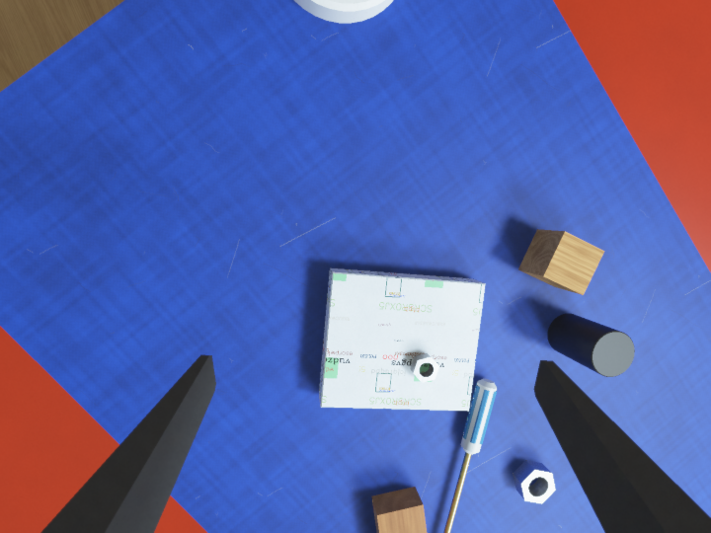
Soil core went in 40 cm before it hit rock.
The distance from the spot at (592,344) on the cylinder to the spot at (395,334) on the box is 13 cm.
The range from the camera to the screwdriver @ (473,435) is 32 cm.
